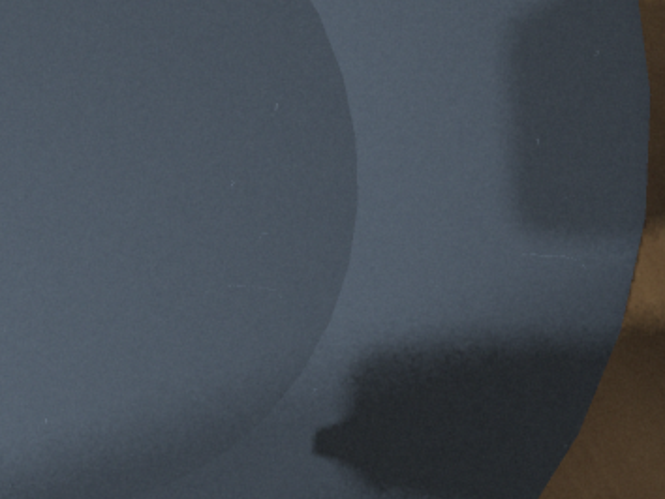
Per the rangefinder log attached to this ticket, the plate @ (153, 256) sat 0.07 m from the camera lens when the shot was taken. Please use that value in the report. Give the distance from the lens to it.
0.07 m

